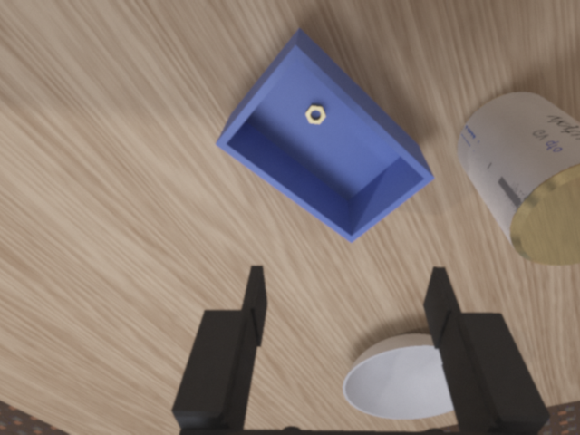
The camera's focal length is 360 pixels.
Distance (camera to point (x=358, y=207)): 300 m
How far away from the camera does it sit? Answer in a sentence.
Roughly 297mm. The 300 m figure must have the wrong number or unit.

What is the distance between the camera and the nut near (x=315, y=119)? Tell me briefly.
Estimated at 270mm.

